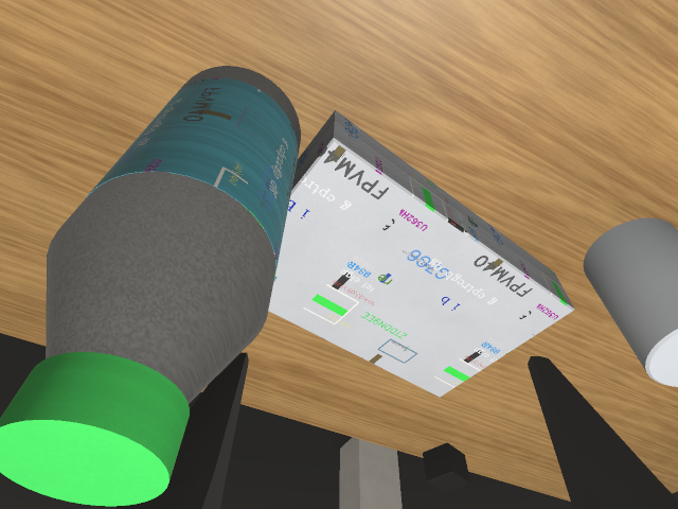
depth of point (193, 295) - 9.2 centimeters
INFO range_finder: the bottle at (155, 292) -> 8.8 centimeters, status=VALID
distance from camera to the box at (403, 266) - 19.6 centimeters
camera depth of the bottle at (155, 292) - 8.8 centimeters
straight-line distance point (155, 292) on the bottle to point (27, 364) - 175.2 centimeters
